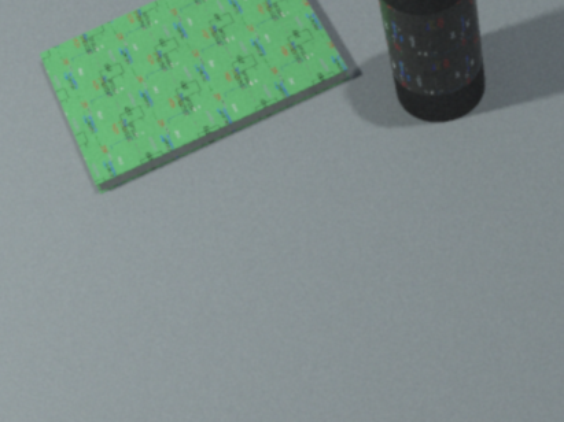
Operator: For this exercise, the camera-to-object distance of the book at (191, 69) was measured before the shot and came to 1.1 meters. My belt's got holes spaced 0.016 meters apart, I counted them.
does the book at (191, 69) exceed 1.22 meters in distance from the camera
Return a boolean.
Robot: false
